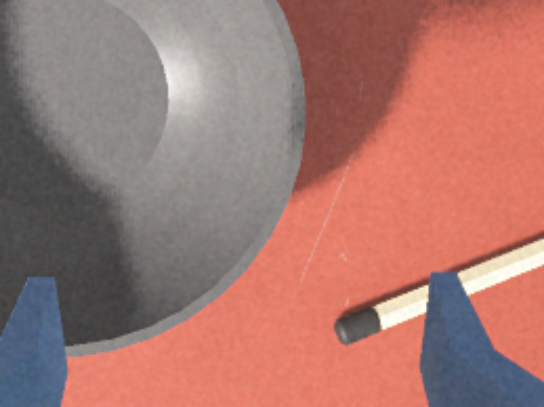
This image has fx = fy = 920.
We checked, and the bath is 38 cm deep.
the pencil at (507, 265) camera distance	28.5 cm.
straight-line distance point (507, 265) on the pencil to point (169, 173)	11.2 cm.
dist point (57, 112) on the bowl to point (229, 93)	4.4 cm.
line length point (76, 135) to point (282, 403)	10.5 cm.
